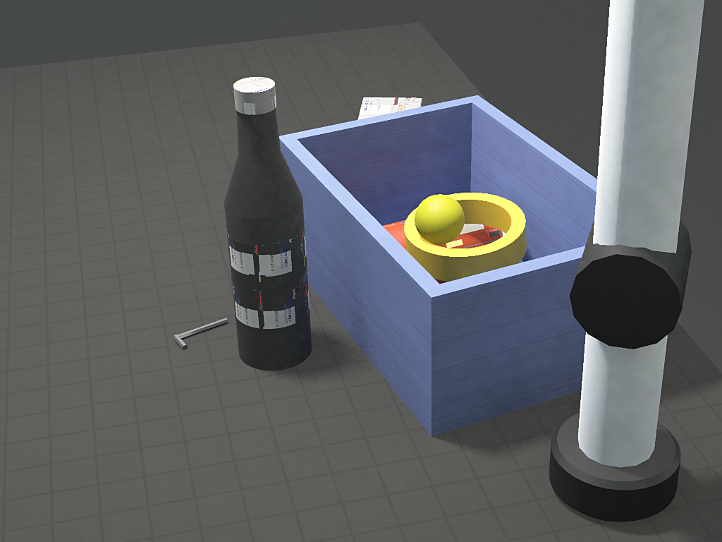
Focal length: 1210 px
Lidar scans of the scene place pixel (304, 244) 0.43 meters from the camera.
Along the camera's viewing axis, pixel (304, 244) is 0.43 meters out.
